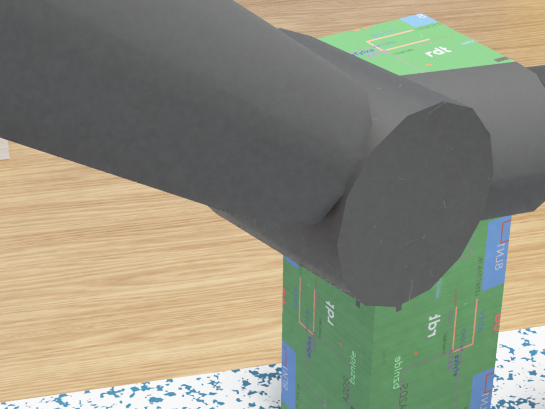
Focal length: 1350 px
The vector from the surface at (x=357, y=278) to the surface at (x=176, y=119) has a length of 12.3 cm.
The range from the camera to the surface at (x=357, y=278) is 40.9 cm.
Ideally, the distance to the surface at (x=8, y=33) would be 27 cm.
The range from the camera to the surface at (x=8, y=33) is 24.6 cm.
